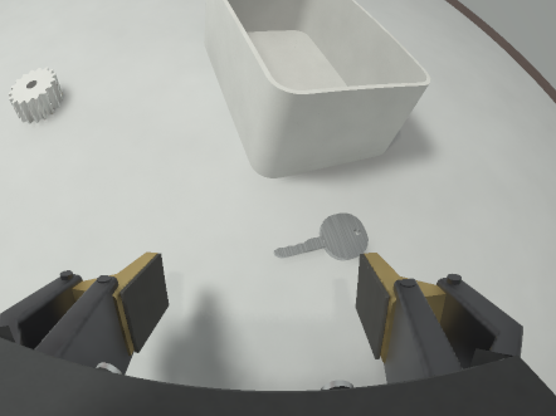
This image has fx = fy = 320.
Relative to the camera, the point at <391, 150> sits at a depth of 222 millimeters.
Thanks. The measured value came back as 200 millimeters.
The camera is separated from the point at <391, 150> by 200 millimeters.
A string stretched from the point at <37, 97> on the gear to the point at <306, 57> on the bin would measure 199 millimeters.
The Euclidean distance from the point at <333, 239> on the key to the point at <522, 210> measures 172 millimeters.
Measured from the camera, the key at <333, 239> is 157 millimeters away.
